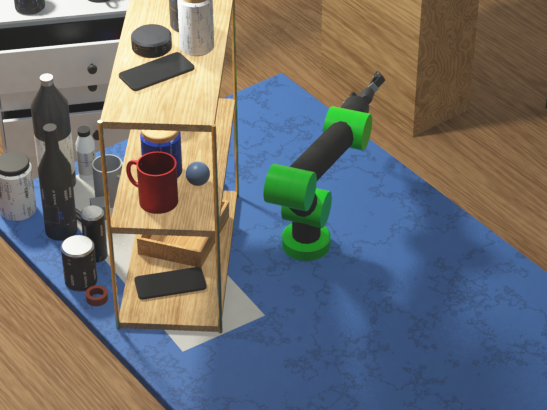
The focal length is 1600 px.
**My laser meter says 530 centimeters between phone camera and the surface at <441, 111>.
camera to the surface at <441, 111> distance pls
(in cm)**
It's 530 centimeters.

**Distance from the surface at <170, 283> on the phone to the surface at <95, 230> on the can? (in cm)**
I get 21 centimeters.

